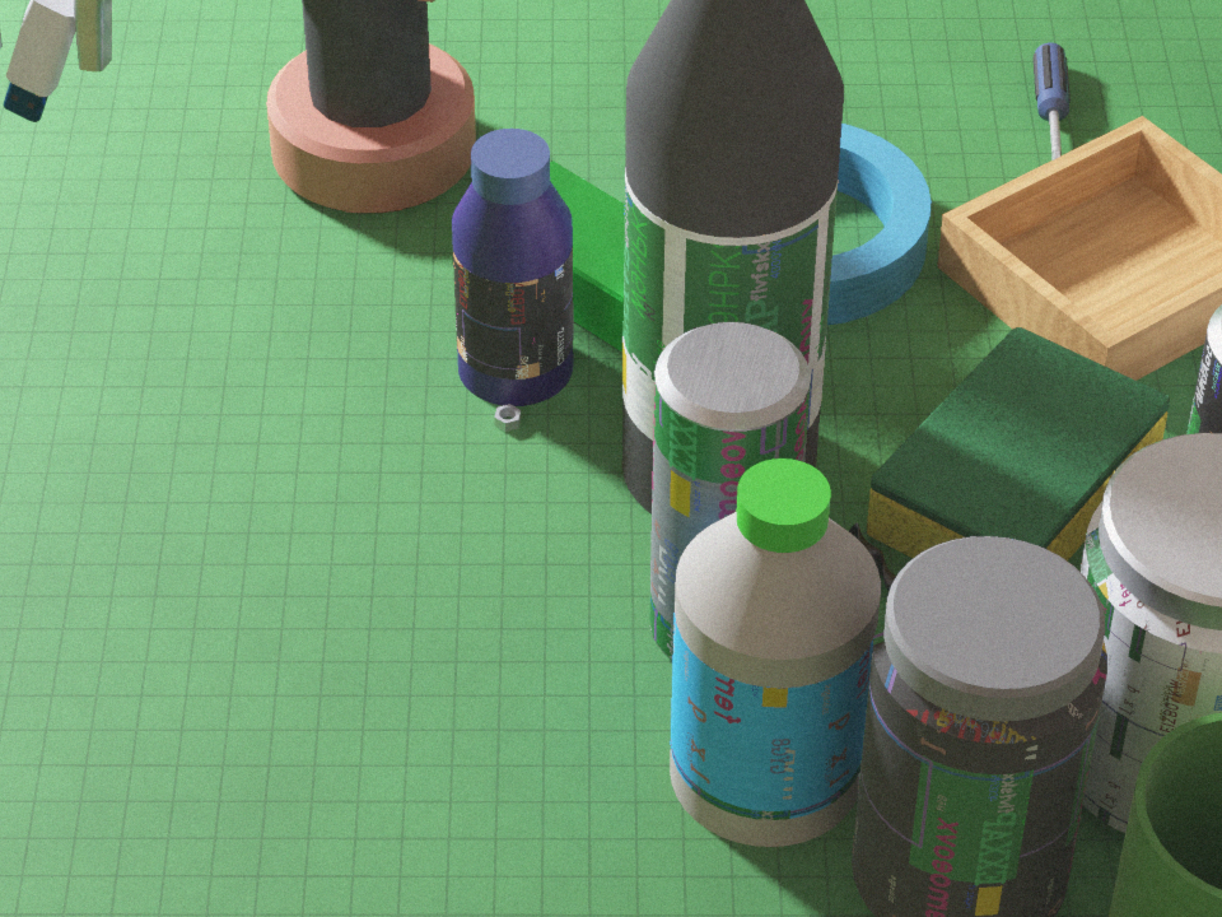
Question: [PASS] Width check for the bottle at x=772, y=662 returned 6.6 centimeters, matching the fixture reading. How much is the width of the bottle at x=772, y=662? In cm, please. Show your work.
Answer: Real span = 6.6 cm (given)
Answer: 6.6 cm
